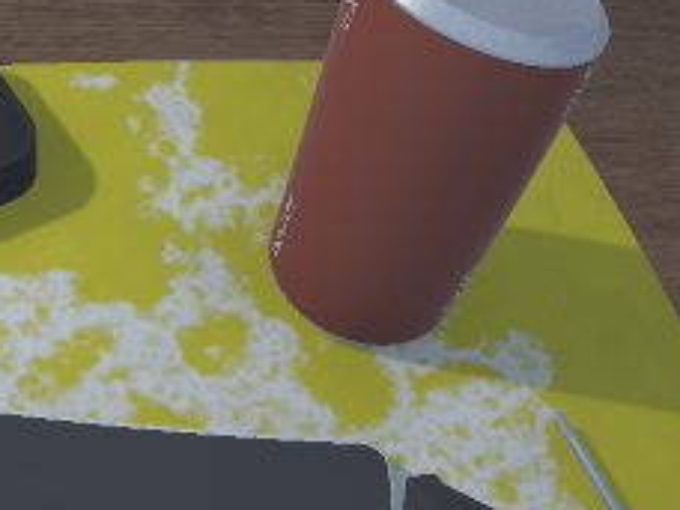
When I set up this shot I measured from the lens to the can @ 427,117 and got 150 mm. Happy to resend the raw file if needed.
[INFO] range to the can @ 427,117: 150 mm
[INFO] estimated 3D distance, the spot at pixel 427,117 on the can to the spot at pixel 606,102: 1386 mm
